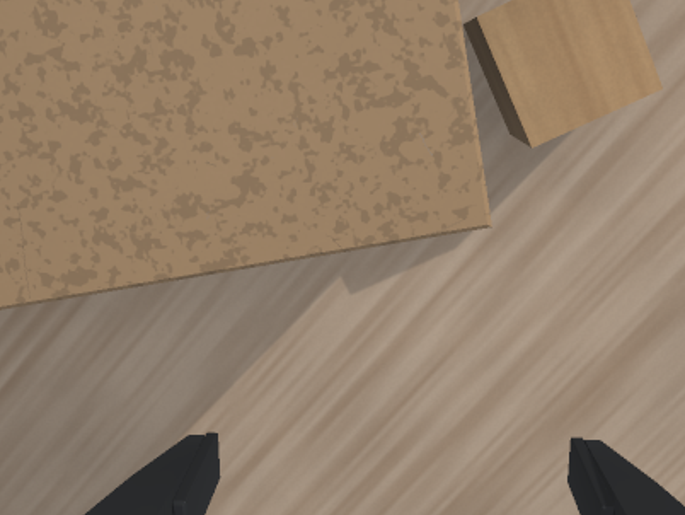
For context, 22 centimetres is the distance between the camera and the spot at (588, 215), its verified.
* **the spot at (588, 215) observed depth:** 22 centimetres.
